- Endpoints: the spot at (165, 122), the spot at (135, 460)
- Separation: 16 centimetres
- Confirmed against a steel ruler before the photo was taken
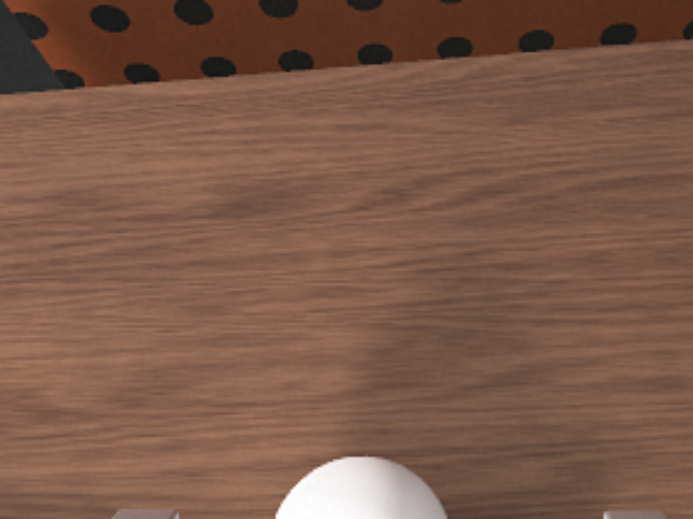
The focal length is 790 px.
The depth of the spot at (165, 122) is 38.4 centimetres.
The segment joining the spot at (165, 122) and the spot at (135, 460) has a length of 16 centimetres.
